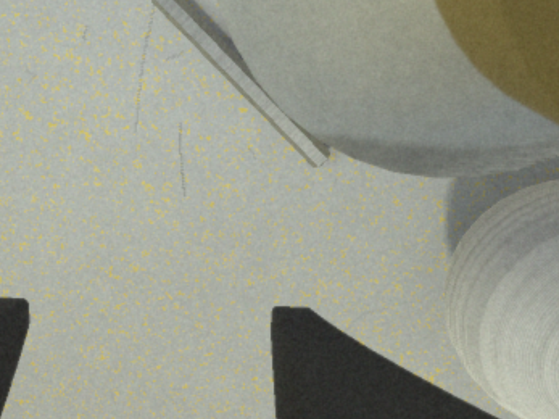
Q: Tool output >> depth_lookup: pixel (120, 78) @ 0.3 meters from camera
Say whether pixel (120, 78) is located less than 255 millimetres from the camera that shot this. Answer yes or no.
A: no
